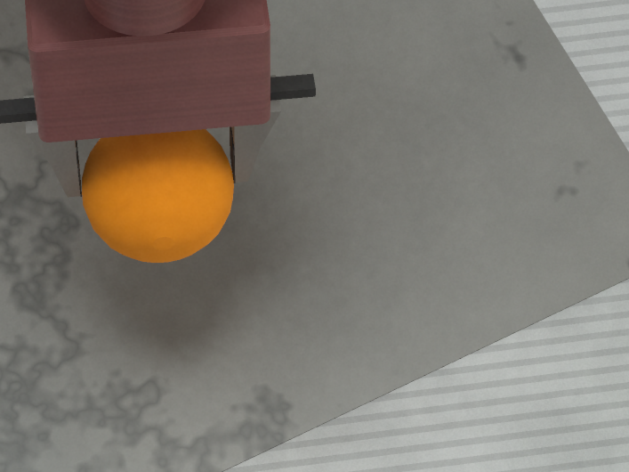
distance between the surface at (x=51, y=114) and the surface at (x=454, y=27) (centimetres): 30.4
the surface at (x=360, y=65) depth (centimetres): 113.9
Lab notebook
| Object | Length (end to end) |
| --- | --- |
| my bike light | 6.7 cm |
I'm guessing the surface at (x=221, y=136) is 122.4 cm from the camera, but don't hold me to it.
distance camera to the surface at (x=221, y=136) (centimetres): 112.1
